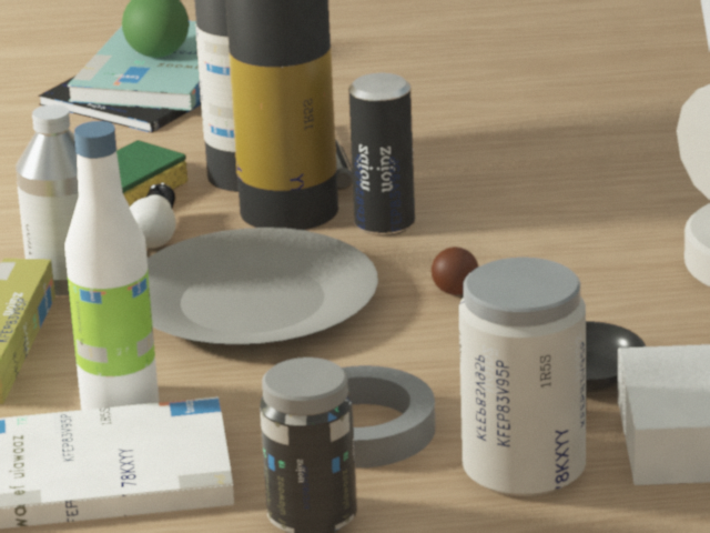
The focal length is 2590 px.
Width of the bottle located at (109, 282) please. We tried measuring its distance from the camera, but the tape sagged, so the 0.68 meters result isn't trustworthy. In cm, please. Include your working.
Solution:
Distance from the camera ≈ 193.1 cm
Opposite edges: (68, 267), (146, 260)
Size in pixels = √((146 - 68)² + (267 - 260)²) = 78 px
Actual size = distance from the camera · size in pixels / focal length = 193.1 · 78 / 2590 = 5.8 cm
